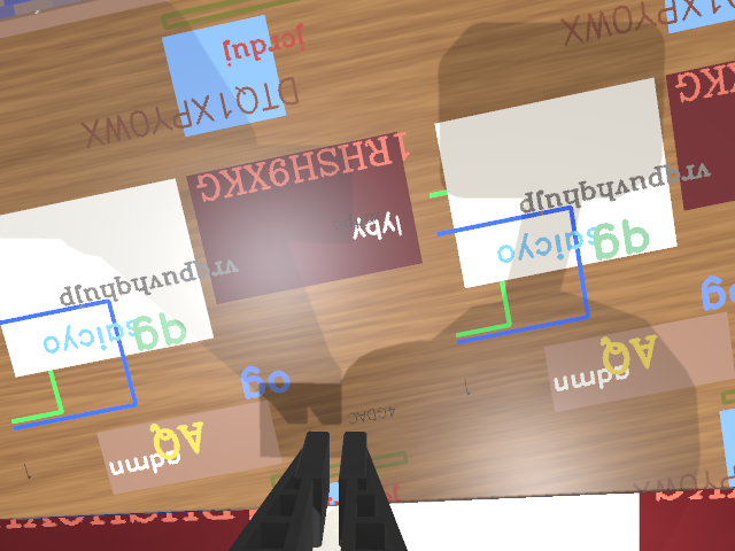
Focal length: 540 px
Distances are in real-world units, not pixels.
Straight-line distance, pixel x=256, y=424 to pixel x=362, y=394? 40 millimeters
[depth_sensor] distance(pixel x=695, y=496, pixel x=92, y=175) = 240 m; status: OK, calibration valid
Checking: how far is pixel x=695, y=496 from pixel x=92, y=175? About 240 millimeters, going by the photo. Is 240 m a typo?
